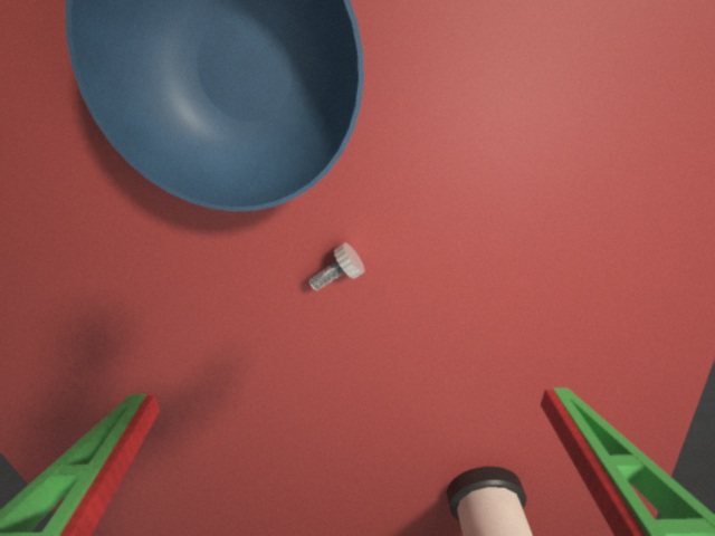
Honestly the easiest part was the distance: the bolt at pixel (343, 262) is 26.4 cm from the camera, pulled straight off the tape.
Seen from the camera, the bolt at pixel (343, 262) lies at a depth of 26.4 cm.
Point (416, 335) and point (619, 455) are 25.8 cm apart.
